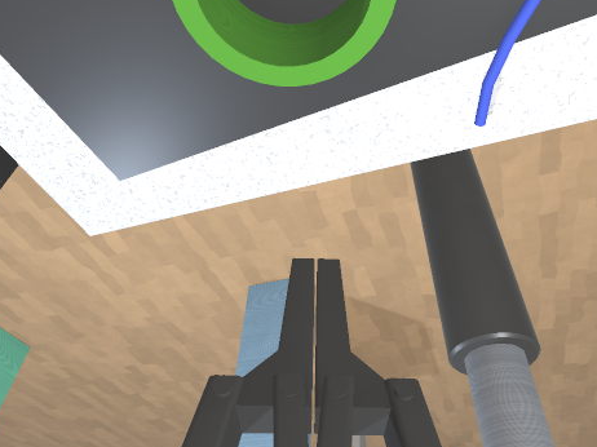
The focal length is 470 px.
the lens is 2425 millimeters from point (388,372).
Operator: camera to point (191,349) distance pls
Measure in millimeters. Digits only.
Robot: 2327
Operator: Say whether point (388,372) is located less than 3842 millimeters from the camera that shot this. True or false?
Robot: true
